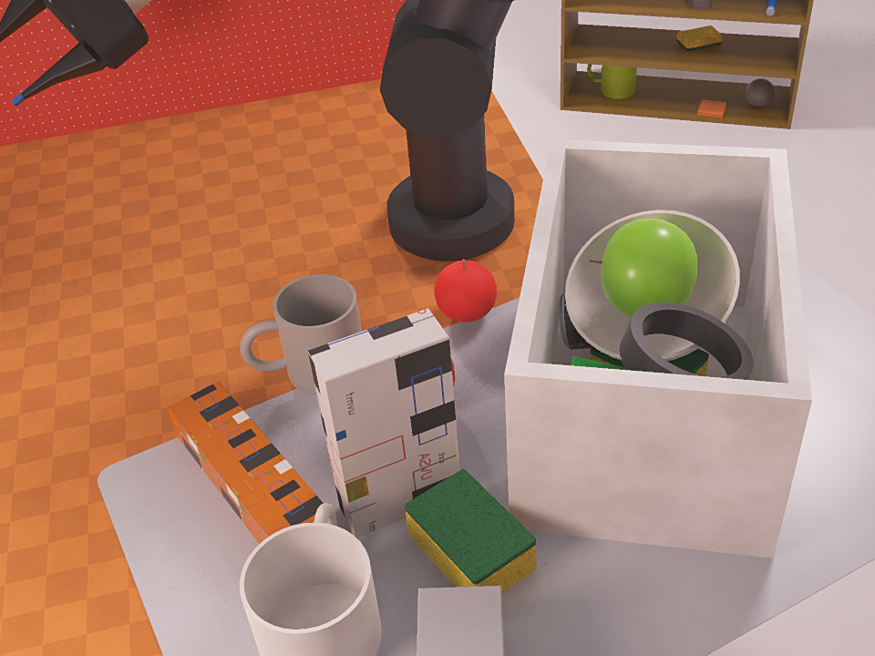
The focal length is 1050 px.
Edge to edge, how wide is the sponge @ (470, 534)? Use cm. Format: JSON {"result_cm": 6.6}
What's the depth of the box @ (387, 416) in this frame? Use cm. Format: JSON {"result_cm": 75.8}
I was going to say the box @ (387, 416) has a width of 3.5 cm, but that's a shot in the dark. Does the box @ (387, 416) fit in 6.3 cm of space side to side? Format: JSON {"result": false}
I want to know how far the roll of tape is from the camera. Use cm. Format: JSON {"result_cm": 80.1}
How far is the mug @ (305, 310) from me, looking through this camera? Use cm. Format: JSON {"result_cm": 96.8}
